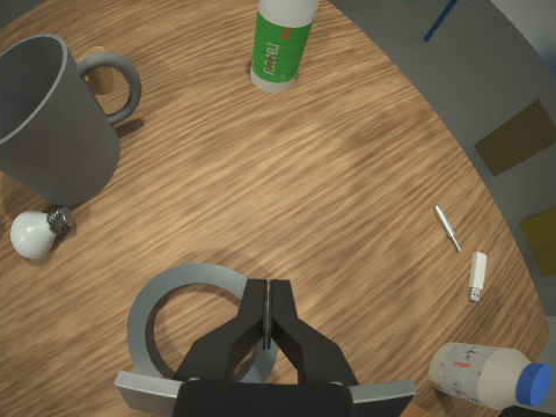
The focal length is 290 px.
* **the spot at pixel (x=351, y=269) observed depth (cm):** 22.5
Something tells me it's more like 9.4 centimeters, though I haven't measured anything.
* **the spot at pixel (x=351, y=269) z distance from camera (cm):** 22.5
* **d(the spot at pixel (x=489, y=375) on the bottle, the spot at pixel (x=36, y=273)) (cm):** 35.9
